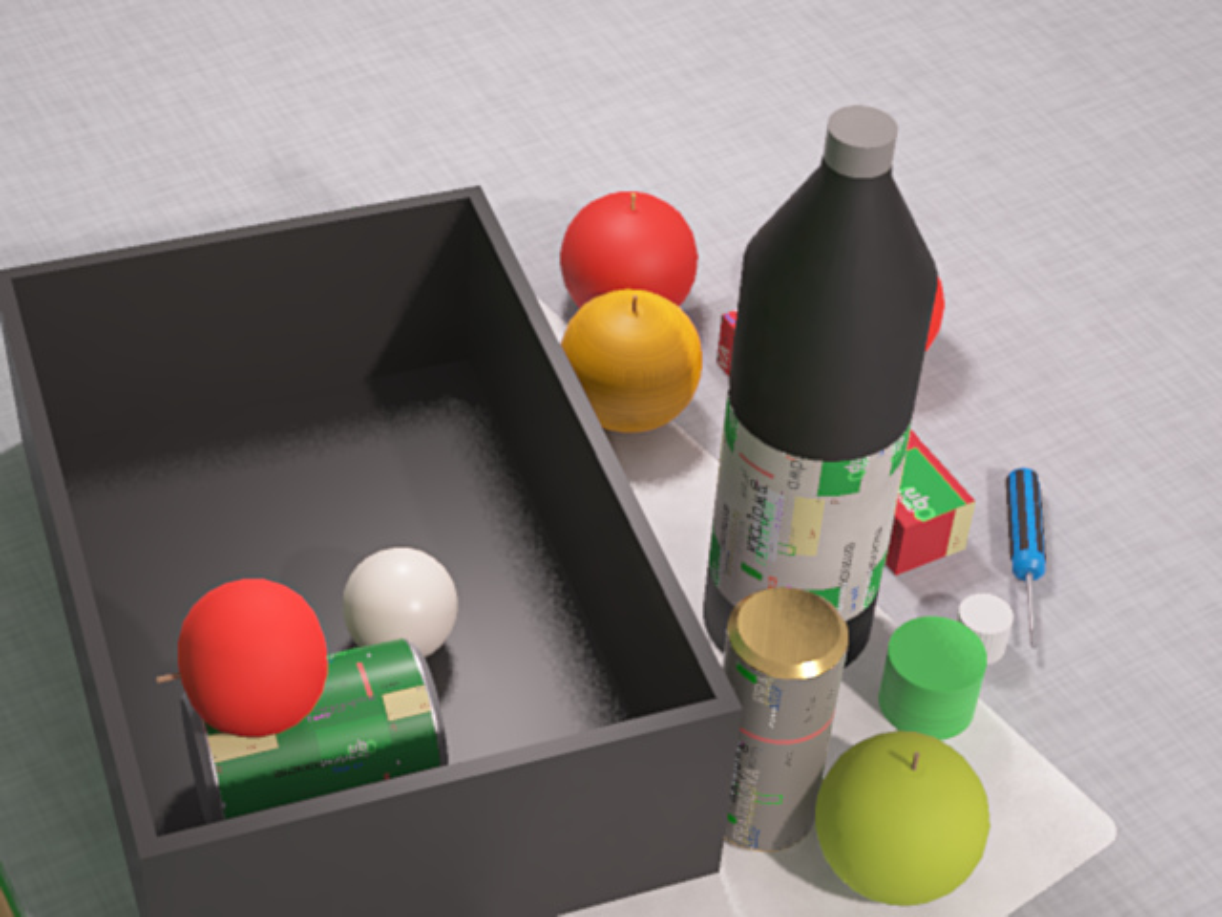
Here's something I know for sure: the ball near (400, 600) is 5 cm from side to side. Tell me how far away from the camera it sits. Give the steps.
Physical size = 5.0 cm (given)
Edges: (344, 591), (455, 608)
Size in the image = sqrt((455 - 344)^2 + (608 - 591)^2) = 112 px
Focal length ≈ 2300 px
Distance = focal length * physical size / size in the image = 2300 * 5.0 / 112 = 102.7 cm
